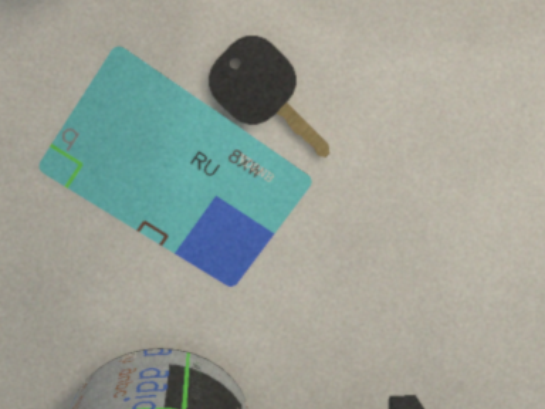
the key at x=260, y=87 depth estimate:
22.2 cm.
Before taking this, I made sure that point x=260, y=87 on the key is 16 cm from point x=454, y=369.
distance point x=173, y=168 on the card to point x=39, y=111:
5.5 cm.
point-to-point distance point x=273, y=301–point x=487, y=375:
11 cm.
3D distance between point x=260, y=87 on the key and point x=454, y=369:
16 cm.
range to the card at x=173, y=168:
25.3 cm.
